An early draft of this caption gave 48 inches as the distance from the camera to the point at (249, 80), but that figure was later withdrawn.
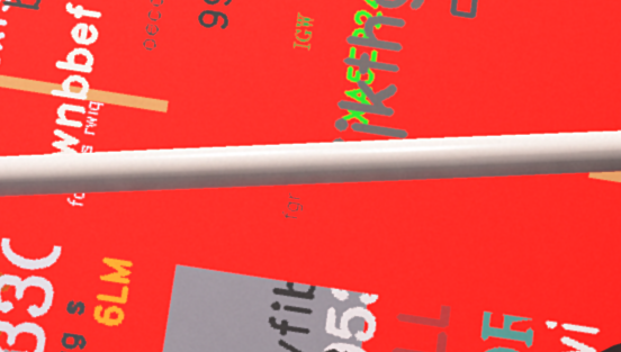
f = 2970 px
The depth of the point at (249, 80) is 35 inches.
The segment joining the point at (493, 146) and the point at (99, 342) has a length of 10 inches.
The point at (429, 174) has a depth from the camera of 25 inches.
